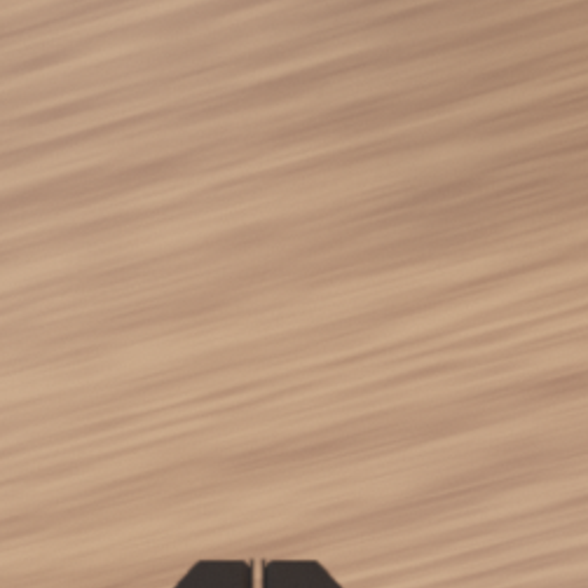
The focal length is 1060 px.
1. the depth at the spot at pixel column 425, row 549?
Its depth is about 19.5 centimeters.
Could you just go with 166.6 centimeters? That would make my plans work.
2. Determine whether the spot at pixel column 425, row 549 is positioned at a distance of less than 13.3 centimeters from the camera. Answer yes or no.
no
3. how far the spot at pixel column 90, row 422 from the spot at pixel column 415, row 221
Straight line: 6.5 centimeters.
